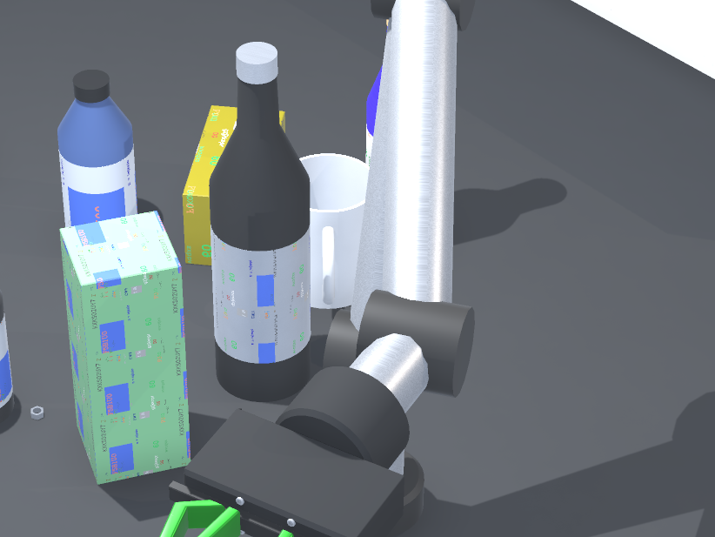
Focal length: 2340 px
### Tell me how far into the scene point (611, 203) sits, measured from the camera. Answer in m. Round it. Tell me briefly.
Estimated at 2.1 m.

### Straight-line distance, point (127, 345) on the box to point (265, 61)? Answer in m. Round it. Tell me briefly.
About 0.2 m apart.

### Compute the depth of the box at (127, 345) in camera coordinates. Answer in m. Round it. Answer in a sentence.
That's 1.7 m.

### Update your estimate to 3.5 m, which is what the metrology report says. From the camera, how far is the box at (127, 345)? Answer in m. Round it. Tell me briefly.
3.5 m.

